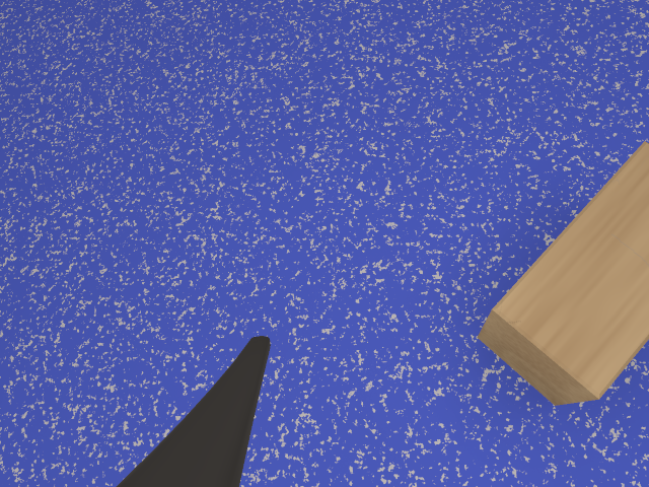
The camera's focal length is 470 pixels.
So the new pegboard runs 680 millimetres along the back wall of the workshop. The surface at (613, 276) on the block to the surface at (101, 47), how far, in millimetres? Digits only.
308
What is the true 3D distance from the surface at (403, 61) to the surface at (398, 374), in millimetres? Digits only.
163
